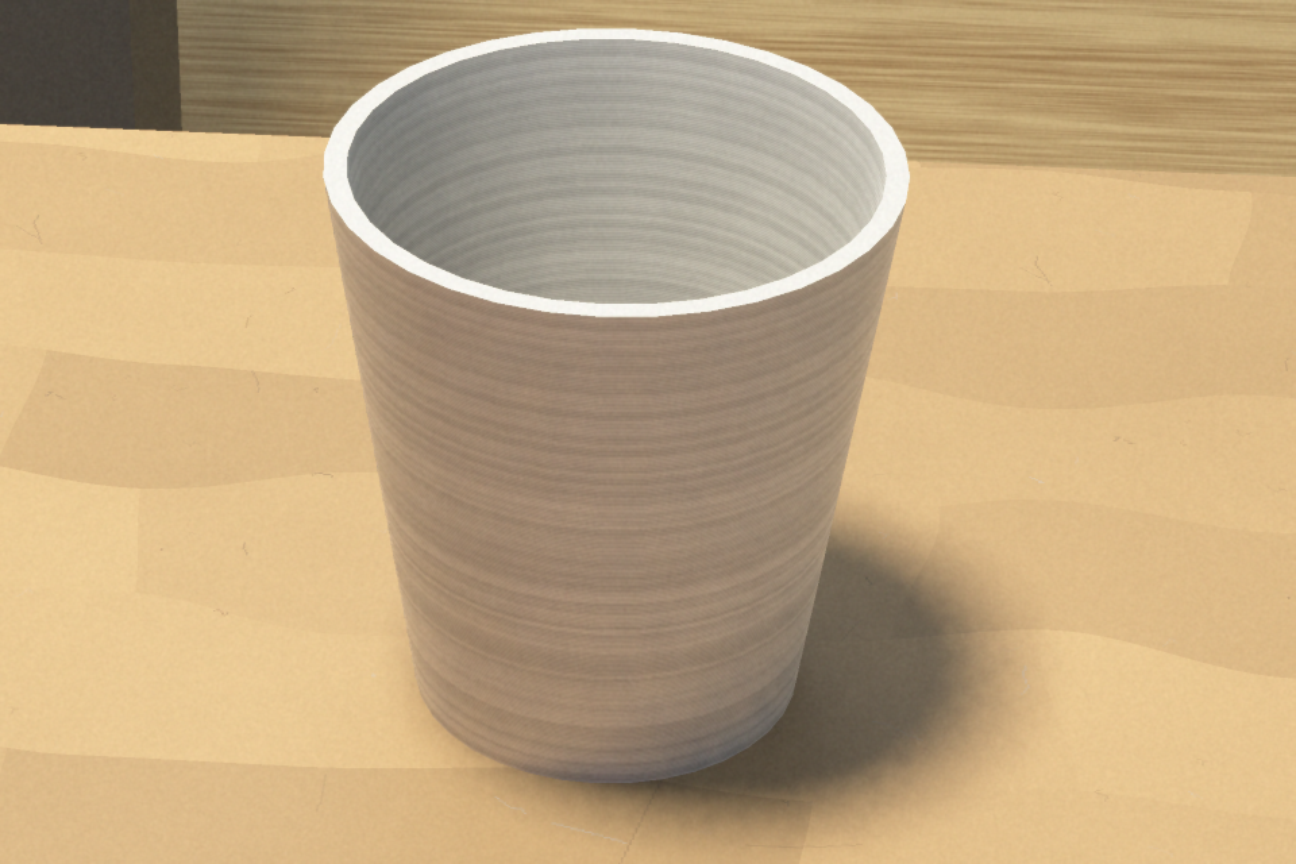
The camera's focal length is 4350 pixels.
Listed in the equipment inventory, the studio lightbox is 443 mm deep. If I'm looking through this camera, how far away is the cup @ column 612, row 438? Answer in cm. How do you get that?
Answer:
True size: about 10.2 cm
Opposite edges: (589, 29), (724, 760)
Size in the image = sqrt((724 - 589)^2 + (760 - 29)^2) = 743 px
Distance = focal length * true size / size in the image = 4350 * 10.2 / 743 = 59.7 cm
